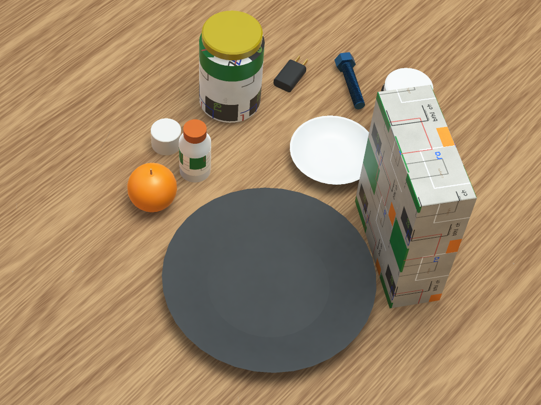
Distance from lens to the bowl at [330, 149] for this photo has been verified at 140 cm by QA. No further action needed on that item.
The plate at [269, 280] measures 25.4 cm across.
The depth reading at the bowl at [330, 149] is 140 cm.
